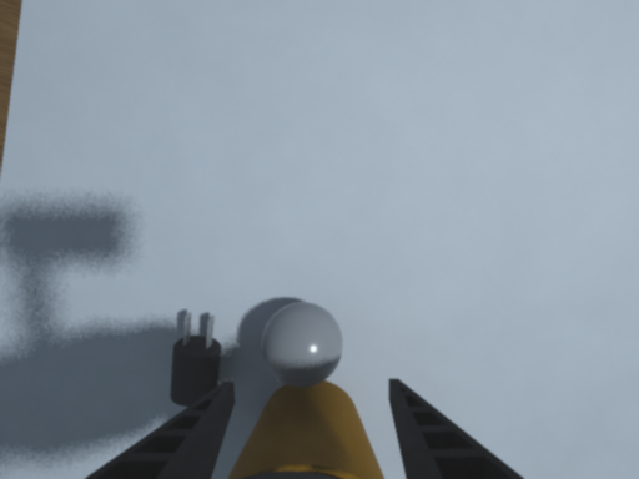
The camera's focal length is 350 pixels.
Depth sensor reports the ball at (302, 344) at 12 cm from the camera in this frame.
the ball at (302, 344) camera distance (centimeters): 12
